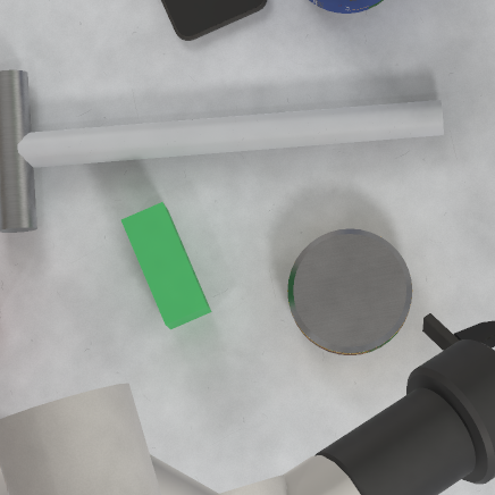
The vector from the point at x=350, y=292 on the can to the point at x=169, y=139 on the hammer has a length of 0.16 m.
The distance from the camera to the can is 1.56 m.
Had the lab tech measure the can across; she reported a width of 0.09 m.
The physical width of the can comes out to 0.09 m.
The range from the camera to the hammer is 1.7 m.
